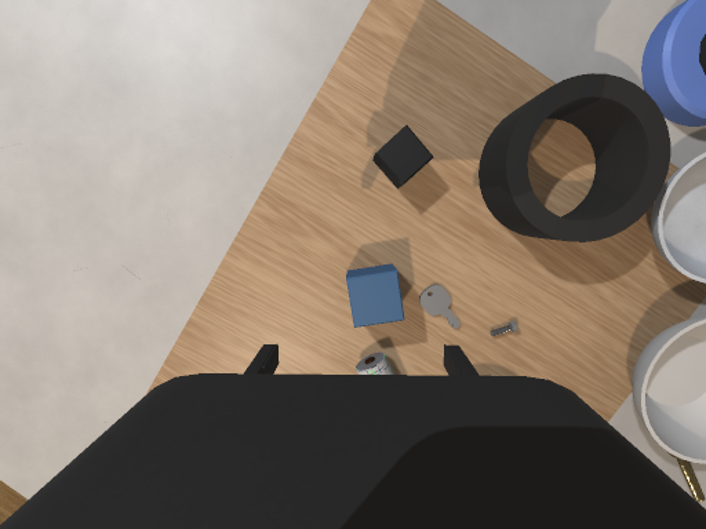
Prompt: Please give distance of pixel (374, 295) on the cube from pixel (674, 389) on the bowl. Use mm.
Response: My estimate is 267mm.

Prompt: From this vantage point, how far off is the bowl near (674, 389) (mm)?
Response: Roughly 283mm.

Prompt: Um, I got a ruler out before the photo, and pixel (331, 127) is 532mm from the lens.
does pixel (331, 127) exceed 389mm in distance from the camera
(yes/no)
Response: yes

